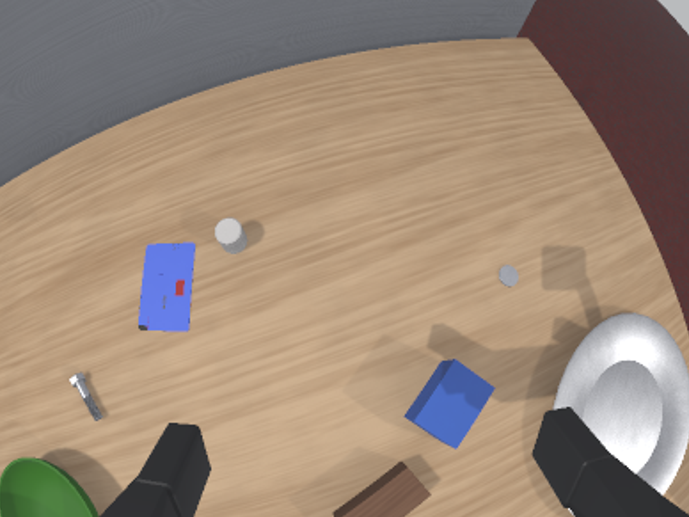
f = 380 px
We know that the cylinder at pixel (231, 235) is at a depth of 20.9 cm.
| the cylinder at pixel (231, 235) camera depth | 20.9 cm |
